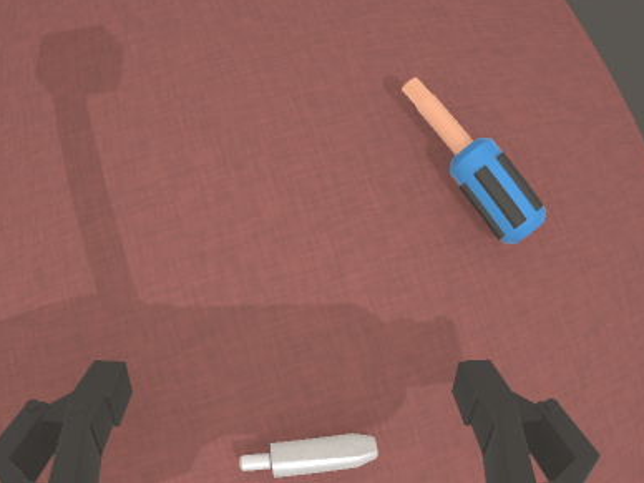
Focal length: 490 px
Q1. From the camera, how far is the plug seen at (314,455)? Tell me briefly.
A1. Depth: 15 cm.

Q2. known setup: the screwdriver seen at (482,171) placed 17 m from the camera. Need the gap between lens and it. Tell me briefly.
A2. I think there's been a mix-up: it looks like 17 cm, not 17 m.

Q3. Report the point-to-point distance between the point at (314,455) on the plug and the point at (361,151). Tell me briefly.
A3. Around 12 cm, point to point.

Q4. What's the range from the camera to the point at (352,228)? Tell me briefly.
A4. Approximately 18 cm.

